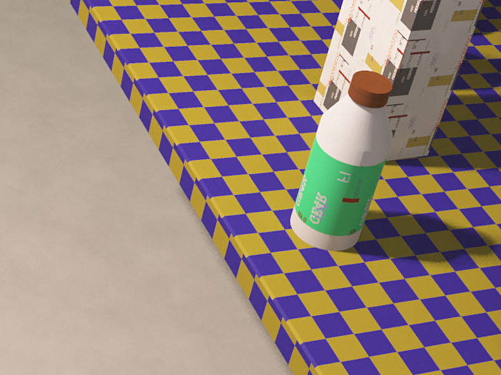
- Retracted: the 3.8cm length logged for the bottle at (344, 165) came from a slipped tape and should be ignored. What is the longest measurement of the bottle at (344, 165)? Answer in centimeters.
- I'd say 14.5cm.
